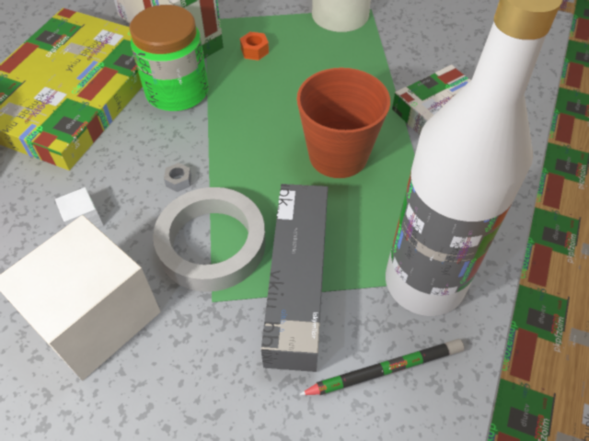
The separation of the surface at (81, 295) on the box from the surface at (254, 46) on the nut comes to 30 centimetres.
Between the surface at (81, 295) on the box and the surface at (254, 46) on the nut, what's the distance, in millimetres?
300
